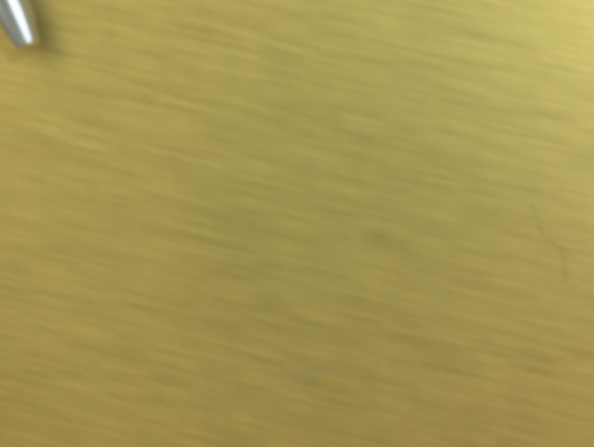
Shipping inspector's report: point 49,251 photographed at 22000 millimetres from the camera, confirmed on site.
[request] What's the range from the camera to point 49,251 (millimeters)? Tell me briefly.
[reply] I think there's been a mix-up: it looks like 239 millimetres, not 22000 millimetres.
